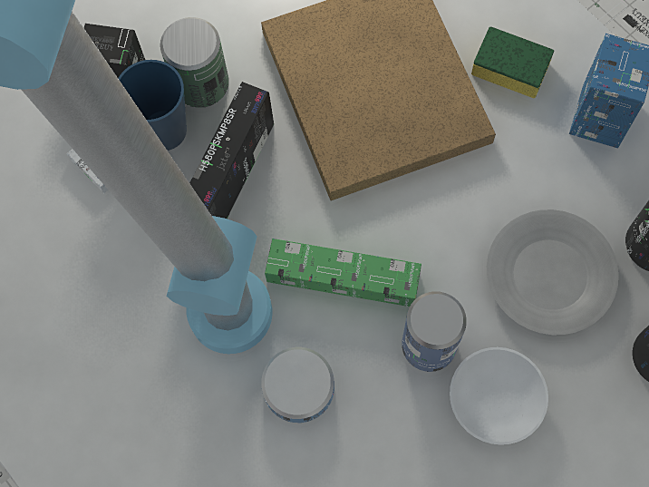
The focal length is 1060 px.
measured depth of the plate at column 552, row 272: 1.31 meters
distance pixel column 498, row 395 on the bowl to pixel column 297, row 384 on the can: 0.24 meters
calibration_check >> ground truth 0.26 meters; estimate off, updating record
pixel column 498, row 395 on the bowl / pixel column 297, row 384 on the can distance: 0.26 meters
